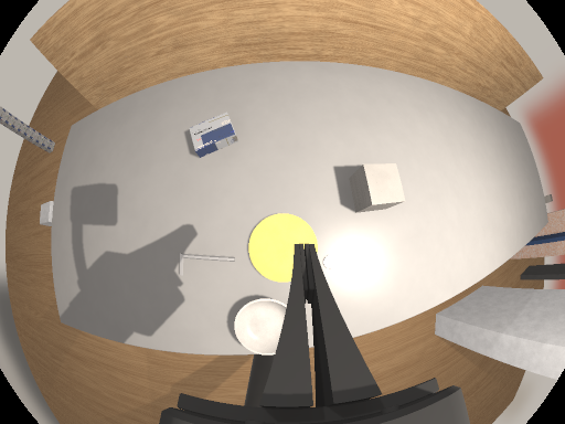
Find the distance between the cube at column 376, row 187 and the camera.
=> 24.5 cm
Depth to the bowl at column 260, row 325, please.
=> 25.6 cm
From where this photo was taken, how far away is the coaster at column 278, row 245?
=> 27.8 cm
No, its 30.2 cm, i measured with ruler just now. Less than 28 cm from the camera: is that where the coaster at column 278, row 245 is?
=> No
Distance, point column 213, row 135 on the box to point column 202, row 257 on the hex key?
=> 20.1 cm
